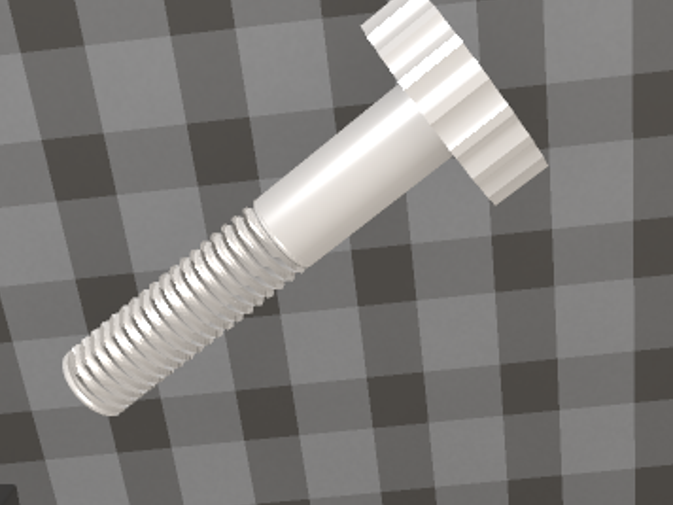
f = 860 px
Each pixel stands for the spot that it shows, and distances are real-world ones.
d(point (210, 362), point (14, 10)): 4.9 cm
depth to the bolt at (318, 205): 9.2 cm
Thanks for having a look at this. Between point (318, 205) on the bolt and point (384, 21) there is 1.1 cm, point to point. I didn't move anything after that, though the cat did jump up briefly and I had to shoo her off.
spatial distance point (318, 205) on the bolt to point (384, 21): 1.1 cm
